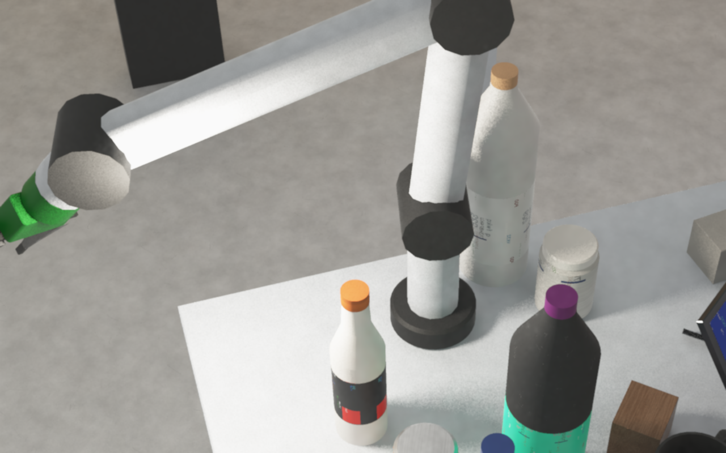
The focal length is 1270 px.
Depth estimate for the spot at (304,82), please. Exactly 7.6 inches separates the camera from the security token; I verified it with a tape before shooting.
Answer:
~48.1 inches
